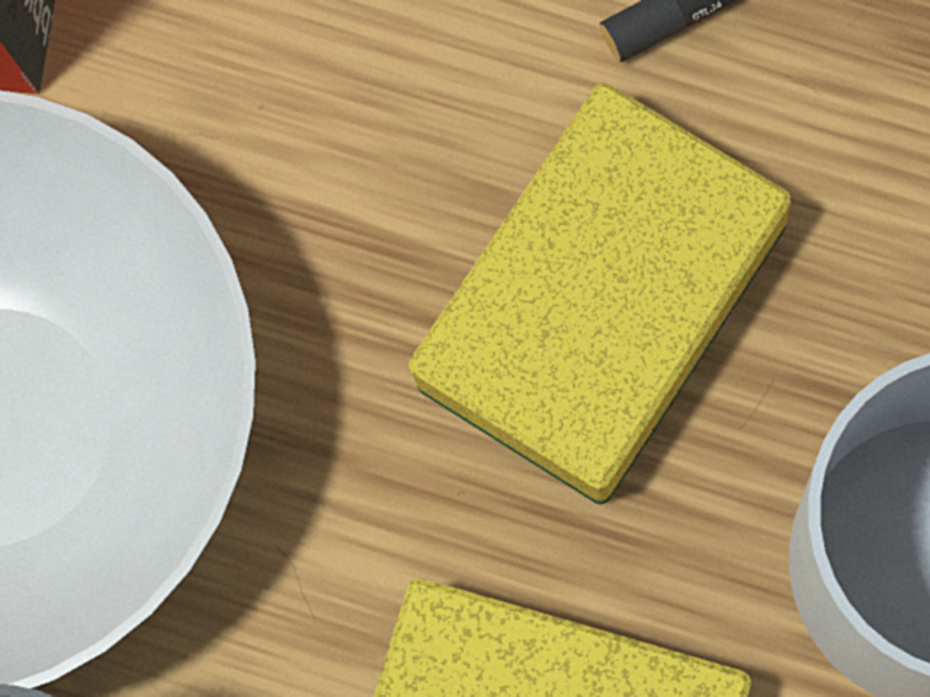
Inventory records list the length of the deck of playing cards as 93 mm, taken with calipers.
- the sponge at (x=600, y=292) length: 108 mm
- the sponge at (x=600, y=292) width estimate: 71 mm
